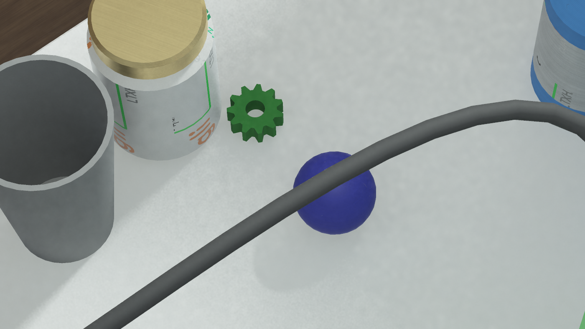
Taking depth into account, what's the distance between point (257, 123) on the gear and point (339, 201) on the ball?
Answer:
3.1 in.
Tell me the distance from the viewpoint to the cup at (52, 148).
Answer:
37.9 in.
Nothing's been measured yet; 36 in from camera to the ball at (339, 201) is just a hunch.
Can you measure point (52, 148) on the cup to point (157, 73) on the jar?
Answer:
3.4 in.
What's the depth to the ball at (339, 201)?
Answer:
37 in.
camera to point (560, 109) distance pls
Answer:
29.8 in.
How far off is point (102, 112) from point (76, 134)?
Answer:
1.9 in.
